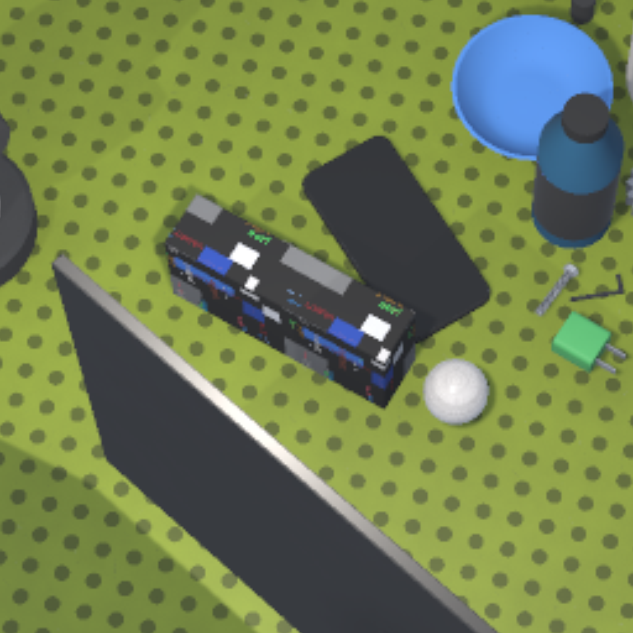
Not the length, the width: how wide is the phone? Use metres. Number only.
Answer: 0.07
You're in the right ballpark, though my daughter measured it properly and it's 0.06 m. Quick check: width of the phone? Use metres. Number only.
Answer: 0.06
